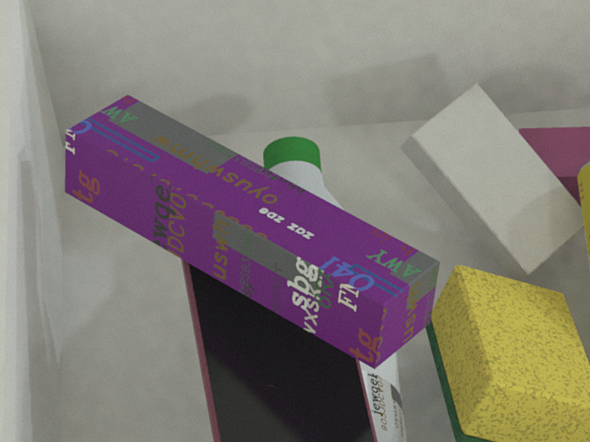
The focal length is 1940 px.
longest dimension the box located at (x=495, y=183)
It's 3.7 in long.

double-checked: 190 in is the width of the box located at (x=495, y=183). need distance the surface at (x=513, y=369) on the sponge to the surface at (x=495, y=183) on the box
Looks like 5.2 in.

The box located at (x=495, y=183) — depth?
The depth is 39.6 in.

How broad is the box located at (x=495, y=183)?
I think there's been a mix-up: it looks like 2.1 in, not 190 in.

